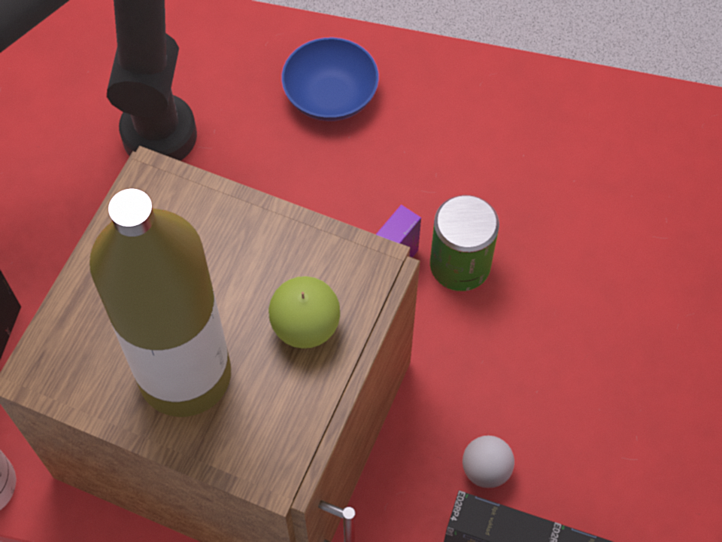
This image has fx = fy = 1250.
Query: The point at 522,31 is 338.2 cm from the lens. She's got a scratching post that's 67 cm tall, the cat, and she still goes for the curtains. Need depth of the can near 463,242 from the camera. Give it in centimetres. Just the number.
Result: 181.3
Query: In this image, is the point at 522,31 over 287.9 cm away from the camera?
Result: Yes.
